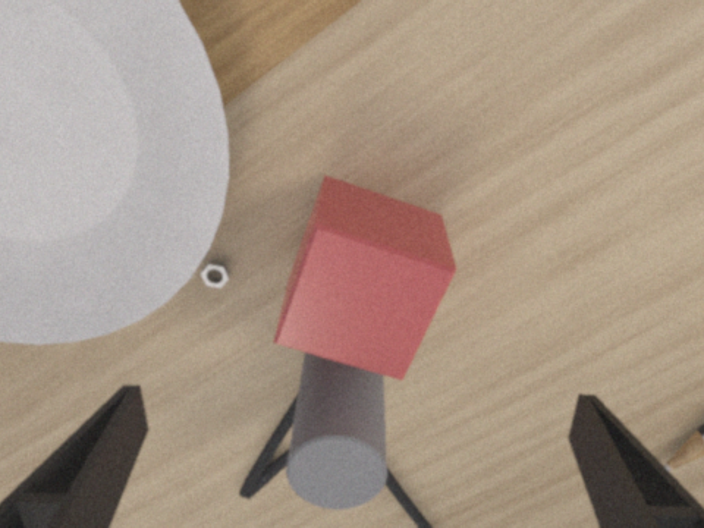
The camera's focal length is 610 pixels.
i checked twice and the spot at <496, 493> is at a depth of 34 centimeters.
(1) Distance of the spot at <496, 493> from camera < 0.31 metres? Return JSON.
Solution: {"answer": false}
